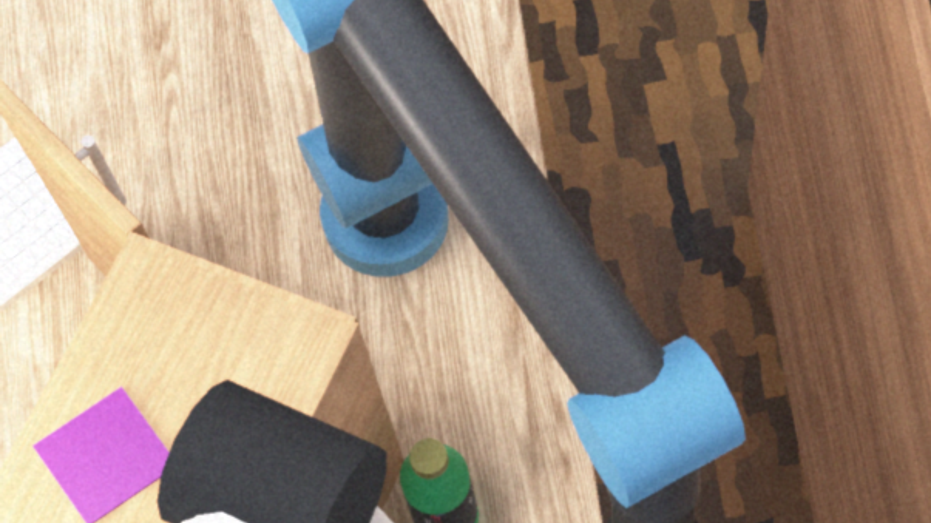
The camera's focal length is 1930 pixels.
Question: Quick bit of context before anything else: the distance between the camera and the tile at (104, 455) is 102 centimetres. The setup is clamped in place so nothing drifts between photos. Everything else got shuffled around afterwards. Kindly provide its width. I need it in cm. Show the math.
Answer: Distance from the camera ≈ 102.0 cm (given)
Edge pixels: (60, 486), (149, 425)
Size in the image = sqrt((149 - 60)^2 + (486 - 425)^2) = 108 px
Actual size = distance from the camera * size in the image / focal length = 102.0 * 108 / 1930 = 5.7 cm
